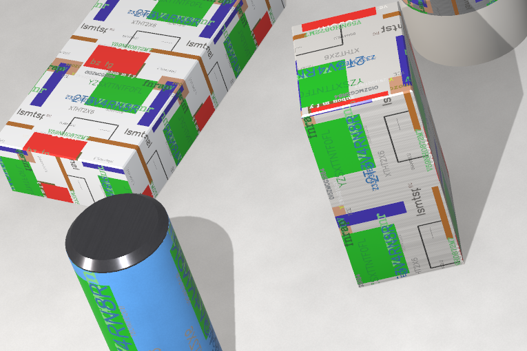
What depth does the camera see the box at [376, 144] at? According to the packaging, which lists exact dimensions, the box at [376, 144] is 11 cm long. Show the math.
Actual size ≈ 11.0 cm (your figure)
Opposite edges: (337, 16), (412, 274)
Size in the image = sqrt((412 - 337)^2 + (274 - 16)^2) = 269 px
Focal length ≈ 2530 px
Distance = focal length * actual size / size in the image = 2530 * 11.0 / 269 = 103.5 cm
